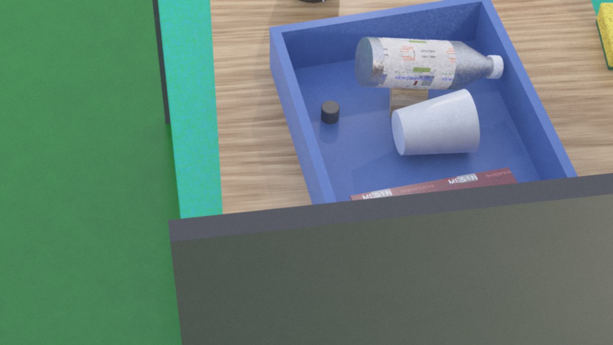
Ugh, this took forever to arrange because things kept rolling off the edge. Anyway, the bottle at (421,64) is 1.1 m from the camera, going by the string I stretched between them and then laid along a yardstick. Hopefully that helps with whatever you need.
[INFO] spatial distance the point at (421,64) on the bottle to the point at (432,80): 0.02 m
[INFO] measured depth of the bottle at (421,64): 1.1 m
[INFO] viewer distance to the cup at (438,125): 1.09 m
